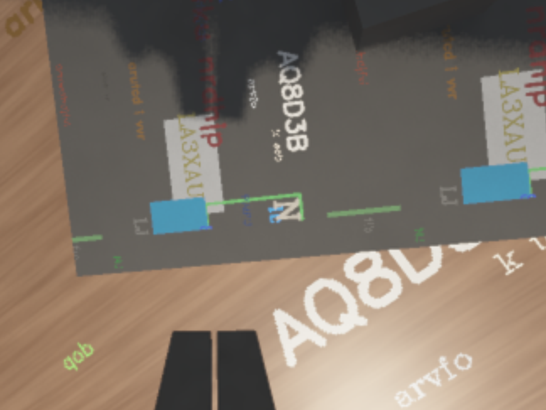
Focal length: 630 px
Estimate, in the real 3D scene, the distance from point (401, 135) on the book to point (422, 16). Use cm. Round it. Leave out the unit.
5
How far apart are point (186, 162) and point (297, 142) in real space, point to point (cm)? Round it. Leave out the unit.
4
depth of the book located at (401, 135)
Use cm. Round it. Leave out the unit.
23
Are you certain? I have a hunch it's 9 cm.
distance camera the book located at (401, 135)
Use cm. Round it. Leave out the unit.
23
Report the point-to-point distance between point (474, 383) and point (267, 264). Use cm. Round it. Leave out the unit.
9
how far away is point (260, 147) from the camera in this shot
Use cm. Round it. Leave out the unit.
23
